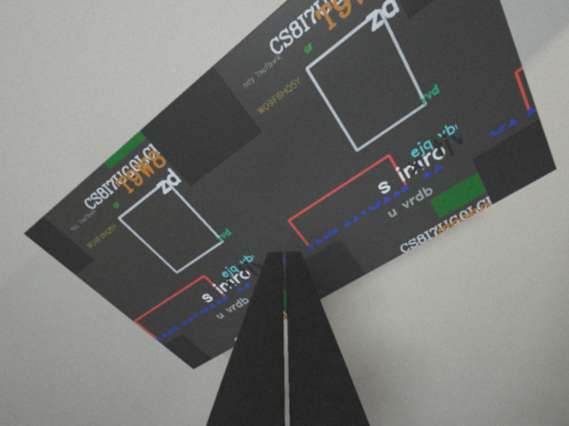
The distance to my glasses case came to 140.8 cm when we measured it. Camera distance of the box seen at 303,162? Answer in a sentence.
Measured from the camera, the box seen at 303,162 is 14.1 cm away.
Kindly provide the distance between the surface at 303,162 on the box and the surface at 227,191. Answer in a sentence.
The surface at 303,162 on the box and the surface at 227,191 are 4.3 cm apart.
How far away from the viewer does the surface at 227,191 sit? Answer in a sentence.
The distance from the camera to the surface at 227,191 is 14.7 cm.
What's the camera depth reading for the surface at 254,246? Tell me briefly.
The depth at the surface at 254,246 is 16.1 cm.
